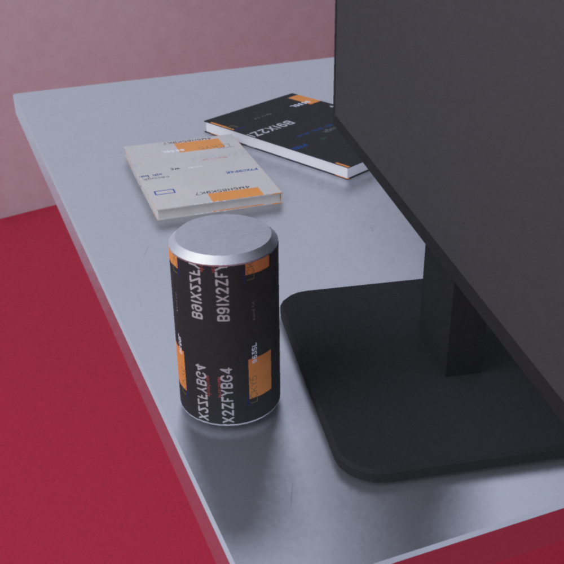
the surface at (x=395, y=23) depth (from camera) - 593 mm
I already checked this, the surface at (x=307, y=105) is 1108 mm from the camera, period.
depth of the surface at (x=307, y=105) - 1108 mm
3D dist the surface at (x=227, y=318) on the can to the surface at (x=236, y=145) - 501 mm
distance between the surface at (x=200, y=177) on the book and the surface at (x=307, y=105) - 256 mm
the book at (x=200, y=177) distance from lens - 909 mm
